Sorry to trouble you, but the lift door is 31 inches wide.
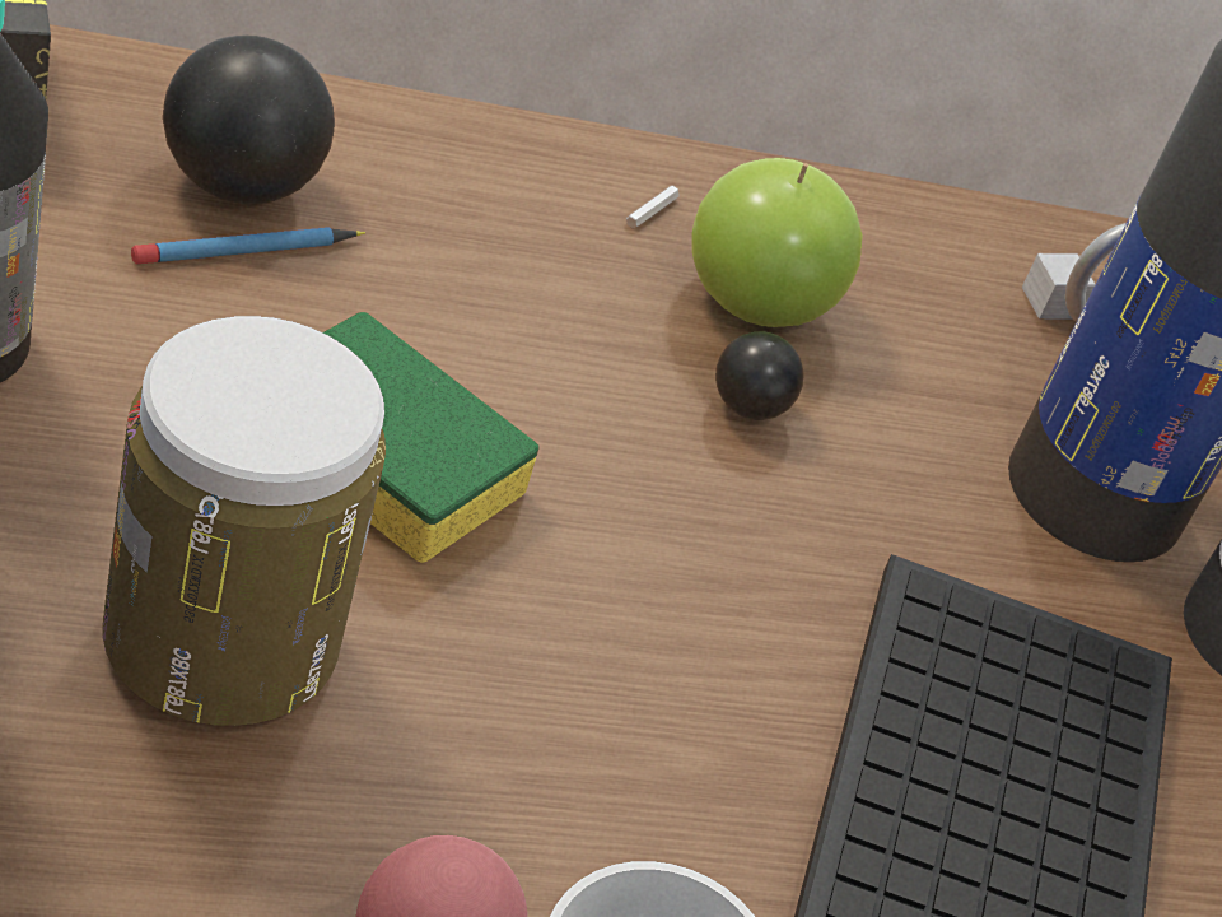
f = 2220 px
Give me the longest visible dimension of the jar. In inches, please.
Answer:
Roughly 5.8 inches.
